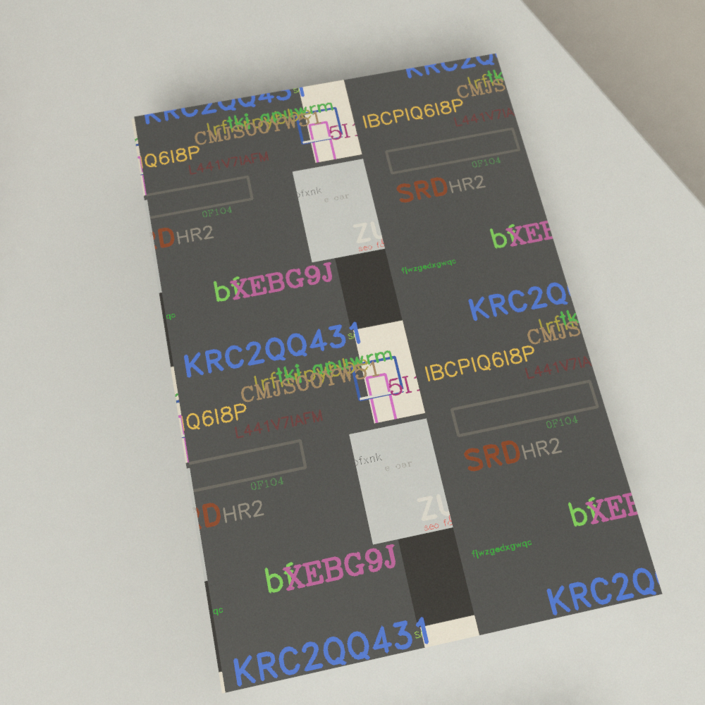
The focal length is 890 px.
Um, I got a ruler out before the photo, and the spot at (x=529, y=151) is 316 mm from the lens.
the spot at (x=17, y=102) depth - 319 mm
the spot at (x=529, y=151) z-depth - 316 mm
